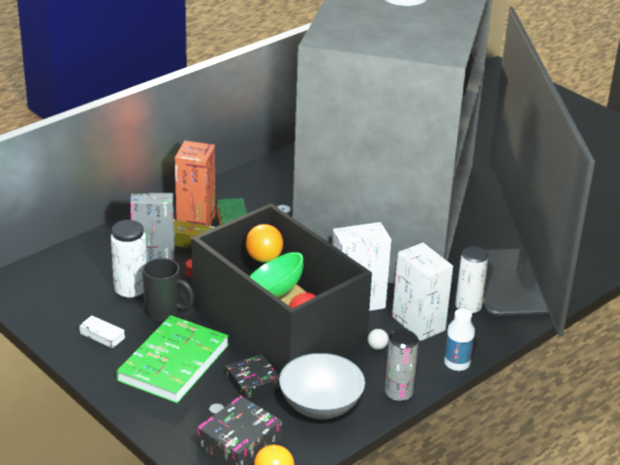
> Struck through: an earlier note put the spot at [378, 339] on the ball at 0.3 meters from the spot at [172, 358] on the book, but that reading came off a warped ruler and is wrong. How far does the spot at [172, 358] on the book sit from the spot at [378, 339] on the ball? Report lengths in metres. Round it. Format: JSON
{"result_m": 0.4}
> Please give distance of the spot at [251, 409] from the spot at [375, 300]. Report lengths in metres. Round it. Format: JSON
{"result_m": 0.4}
